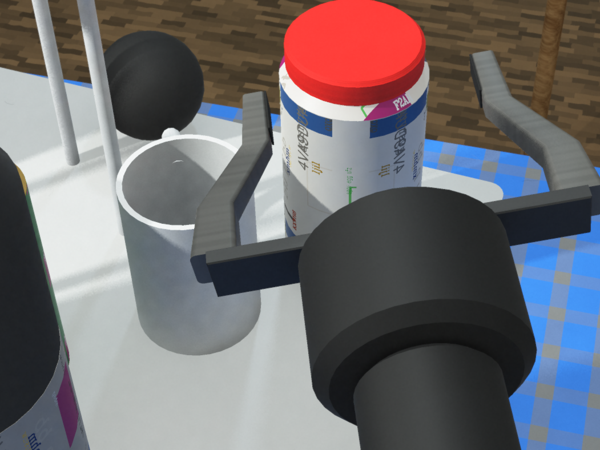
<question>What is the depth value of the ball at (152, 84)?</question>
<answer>Roughly 71.9 centimetres</answer>
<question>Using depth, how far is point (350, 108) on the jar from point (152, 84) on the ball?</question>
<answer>Roughly 18.3 centimetres</answer>
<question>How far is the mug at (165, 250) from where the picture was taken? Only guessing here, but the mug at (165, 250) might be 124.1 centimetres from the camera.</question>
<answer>Roughly 59.2 centimetres</answer>
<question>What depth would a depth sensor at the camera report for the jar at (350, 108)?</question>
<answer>Roughly 57.6 centimetres</answer>
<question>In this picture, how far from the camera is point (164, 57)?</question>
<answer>Roughly 72.3 centimetres</answer>
